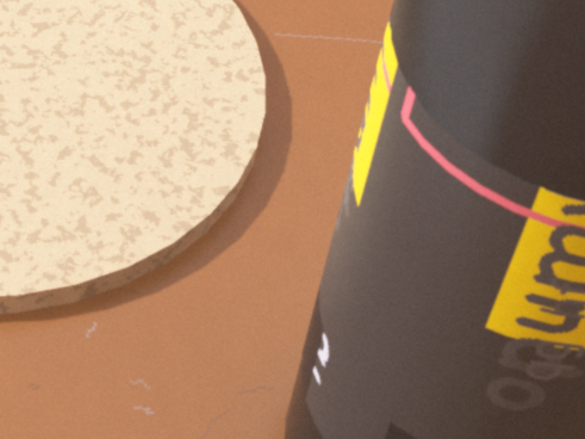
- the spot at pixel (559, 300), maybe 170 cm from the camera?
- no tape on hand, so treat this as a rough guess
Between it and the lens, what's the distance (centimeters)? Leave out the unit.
16.8
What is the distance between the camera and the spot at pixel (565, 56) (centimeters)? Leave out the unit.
14.8
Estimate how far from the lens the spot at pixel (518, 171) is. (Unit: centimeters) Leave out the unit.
15.8
